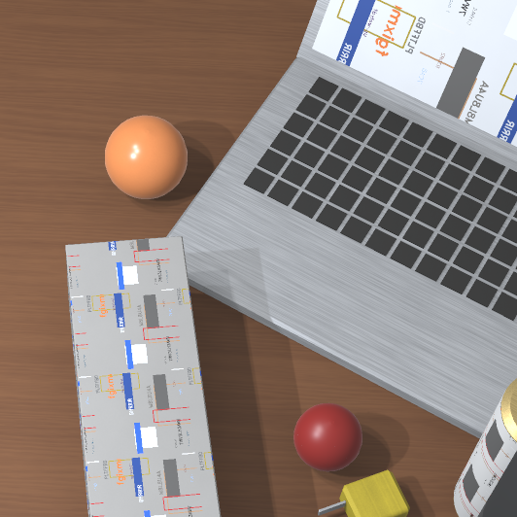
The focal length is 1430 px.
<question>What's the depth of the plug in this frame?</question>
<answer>87.7cm</answer>
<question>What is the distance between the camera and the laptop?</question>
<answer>99.4cm</answer>
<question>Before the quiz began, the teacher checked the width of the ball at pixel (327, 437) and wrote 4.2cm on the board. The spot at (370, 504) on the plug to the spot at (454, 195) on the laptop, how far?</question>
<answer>24.8cm</answer>
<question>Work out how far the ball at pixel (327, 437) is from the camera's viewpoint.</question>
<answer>88.2cm</answer>
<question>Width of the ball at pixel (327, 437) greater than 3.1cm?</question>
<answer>yes</answer>
